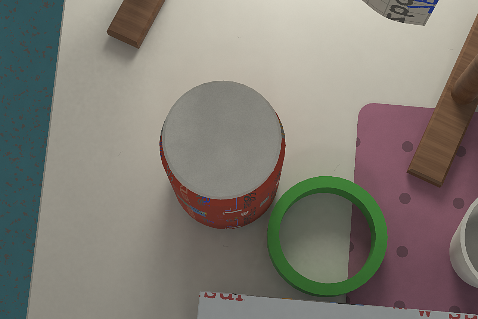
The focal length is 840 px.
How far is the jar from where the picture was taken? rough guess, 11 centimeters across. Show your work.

Actual span ≈ 8.6 cm
Opposite edges: (168, 178), (282, 128)
Span in pixels = √((282 - 168)² + (178 - 128)²) = 124 px
Distance from the camera = focal length · actual span / span in pixels = 840 · 8.6 / 124 = 58.3 cm
